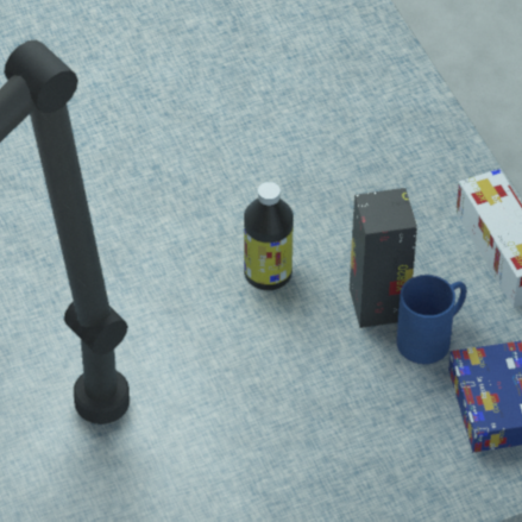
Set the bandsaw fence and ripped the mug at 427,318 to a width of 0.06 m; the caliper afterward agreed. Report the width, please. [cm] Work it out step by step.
True size = 6.0 cm (as stated)
Answer: 6.0 cm
